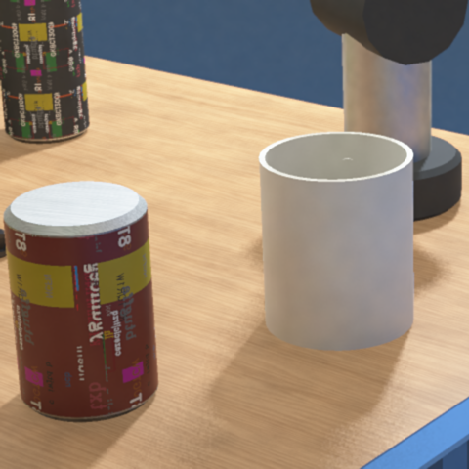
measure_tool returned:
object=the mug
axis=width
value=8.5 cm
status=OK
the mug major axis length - 13.2 cm
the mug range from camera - 95.9 cm
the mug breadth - 8.5 cm
